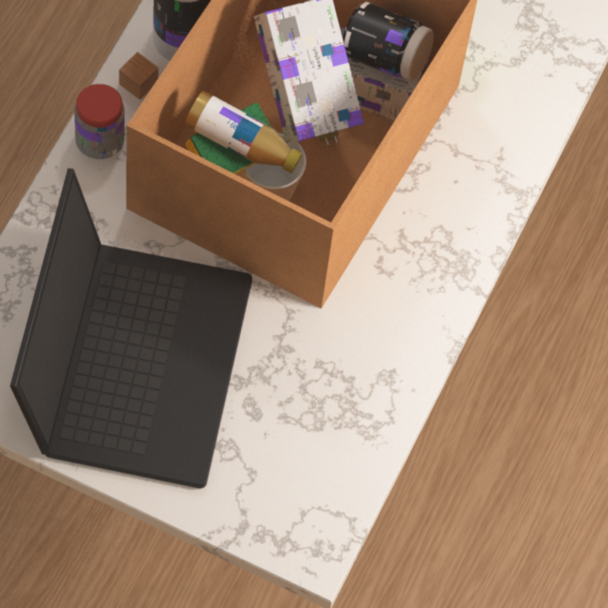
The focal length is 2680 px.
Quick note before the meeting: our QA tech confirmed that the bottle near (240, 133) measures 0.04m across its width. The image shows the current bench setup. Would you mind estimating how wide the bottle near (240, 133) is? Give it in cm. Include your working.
Real span ≈ 4.0 cm (given)
Answer: 4.0 cm
